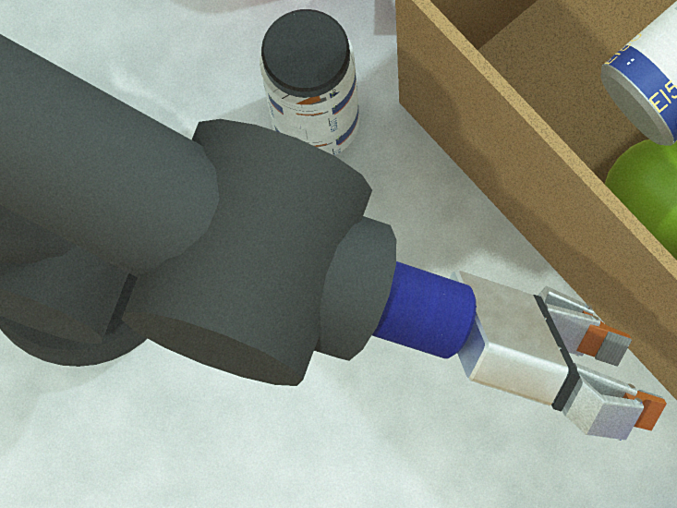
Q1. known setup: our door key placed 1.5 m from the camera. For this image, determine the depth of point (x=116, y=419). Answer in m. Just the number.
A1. 1.5

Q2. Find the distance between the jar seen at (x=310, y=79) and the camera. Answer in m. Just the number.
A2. 1.41

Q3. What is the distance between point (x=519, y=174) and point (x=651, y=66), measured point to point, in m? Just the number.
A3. 0.12

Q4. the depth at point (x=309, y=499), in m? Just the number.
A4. 1.48

